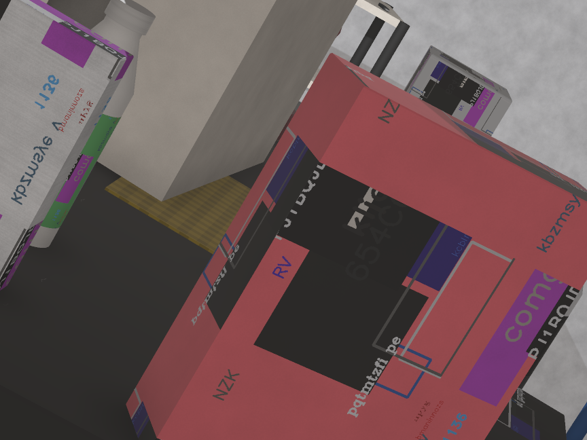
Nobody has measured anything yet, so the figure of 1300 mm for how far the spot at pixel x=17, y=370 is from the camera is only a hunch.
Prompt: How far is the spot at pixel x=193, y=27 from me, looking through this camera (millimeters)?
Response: 1341 mm

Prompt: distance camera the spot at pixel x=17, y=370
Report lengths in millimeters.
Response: 889 mm

